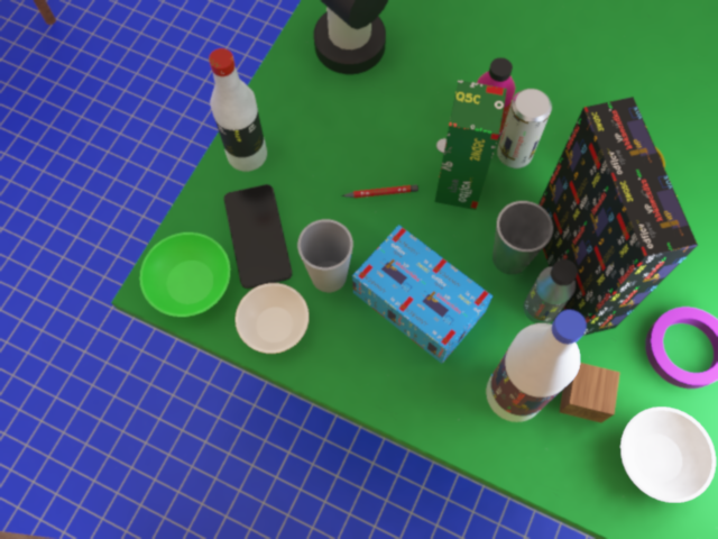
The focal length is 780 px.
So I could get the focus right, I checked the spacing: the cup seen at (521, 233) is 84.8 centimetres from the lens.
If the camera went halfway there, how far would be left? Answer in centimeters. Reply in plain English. It works out to 42.4 centimetres.
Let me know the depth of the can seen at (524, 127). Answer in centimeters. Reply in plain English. The camera is 82.6 centimetres from the can seen at (524, 127).
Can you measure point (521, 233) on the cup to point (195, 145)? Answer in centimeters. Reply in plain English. I get 84.5 centimetres.
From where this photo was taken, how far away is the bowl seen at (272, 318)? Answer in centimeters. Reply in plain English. The depth is 84 centimetres.
